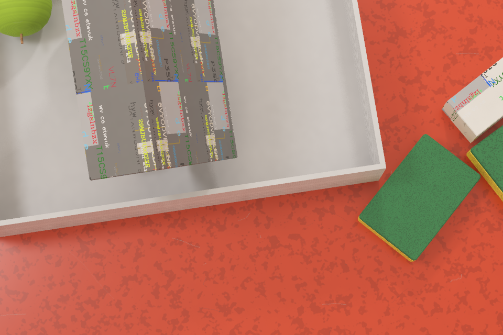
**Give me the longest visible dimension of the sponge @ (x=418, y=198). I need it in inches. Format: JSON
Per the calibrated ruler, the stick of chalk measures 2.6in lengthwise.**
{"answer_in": 4.4}

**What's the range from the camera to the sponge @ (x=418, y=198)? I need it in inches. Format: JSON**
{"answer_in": 37.9}

